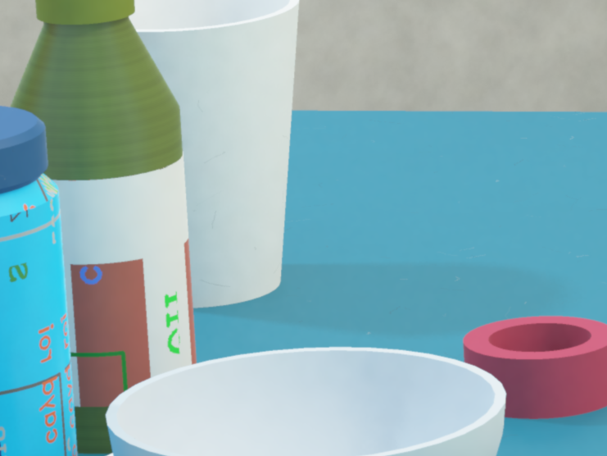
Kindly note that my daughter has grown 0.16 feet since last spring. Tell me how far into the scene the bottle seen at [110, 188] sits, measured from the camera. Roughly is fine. around 5 feet
